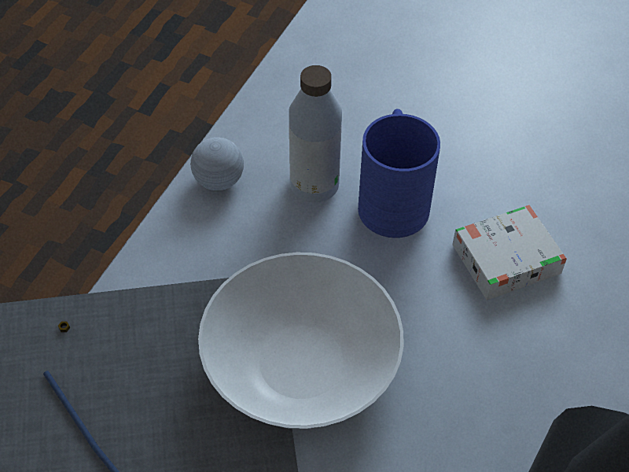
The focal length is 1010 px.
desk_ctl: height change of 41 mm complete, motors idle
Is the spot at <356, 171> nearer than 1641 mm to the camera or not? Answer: yep
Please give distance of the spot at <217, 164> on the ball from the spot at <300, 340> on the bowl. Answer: 210 mm
